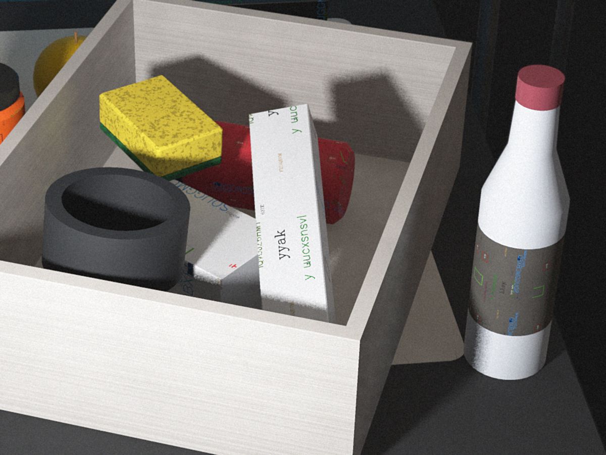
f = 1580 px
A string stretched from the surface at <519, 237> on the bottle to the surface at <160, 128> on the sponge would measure 0.292 meters.
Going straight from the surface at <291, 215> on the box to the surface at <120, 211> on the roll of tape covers 0.122 meters.
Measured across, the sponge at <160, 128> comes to 0.066 meters.
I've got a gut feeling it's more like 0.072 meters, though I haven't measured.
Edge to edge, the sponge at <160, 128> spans 0.066 meters.
